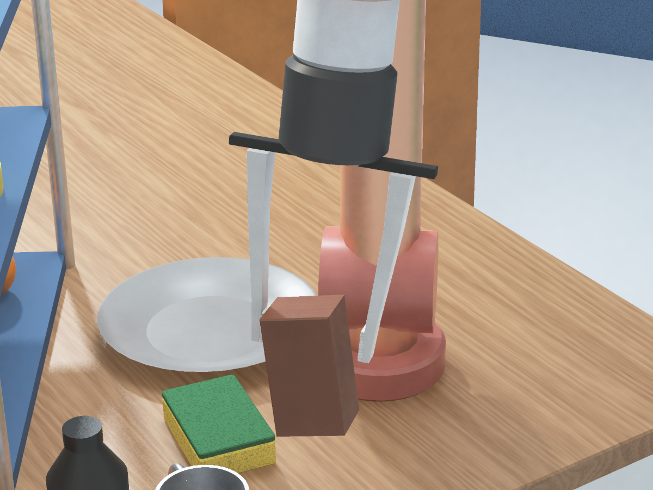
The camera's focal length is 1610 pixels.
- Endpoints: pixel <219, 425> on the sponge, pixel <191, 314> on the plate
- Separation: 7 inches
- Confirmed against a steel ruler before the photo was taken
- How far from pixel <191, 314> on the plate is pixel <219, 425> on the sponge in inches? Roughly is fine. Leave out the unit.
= 7
